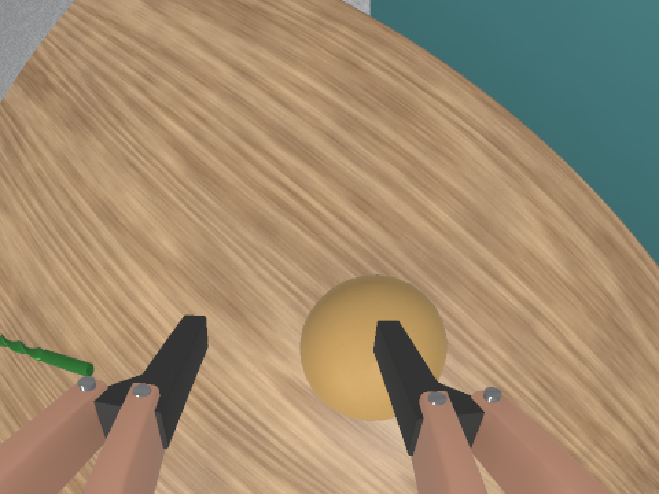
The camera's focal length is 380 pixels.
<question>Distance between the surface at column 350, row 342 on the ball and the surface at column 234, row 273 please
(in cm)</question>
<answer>9.6 centimetres</answer>
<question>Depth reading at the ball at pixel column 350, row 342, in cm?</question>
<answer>13.9 centimetres</answer>
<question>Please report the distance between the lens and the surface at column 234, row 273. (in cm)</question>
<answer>21 centimetres</answer>
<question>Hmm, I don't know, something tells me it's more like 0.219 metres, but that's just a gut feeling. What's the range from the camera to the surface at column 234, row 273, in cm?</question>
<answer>21 centimetres</answer>
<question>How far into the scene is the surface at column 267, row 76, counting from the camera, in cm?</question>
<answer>21.5 centimetres</answer>
